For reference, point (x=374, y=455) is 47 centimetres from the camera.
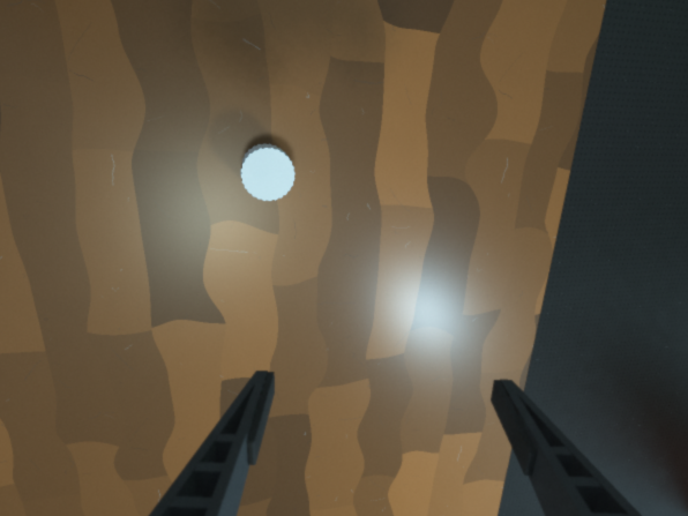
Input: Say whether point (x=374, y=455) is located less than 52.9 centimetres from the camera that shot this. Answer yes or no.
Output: Yes.
